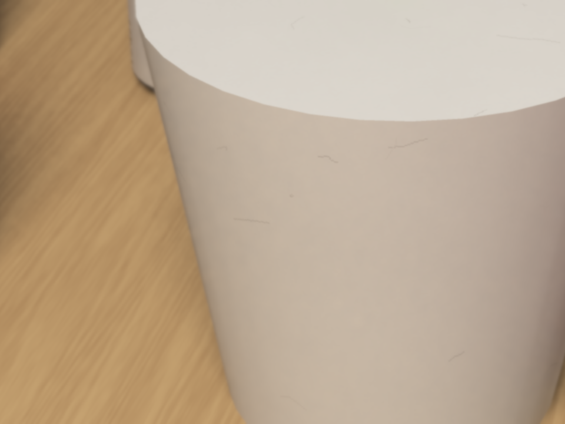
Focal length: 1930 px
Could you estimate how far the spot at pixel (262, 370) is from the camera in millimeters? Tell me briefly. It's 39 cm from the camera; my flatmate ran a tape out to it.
The spot at pixel (262, 370) sits 390 millimeters from the camera.
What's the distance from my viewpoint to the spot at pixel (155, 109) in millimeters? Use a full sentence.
The camera depth at the spot at pixel (155, 109) is 530 millimeters.
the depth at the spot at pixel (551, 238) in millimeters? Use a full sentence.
Seen from the camera, the spot at pixel (551, 238) lies at a depth of 364 millimeters.
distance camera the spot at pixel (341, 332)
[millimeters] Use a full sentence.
The distance from the camera to the spot at pixel (341, 332) is 370 millimeters.
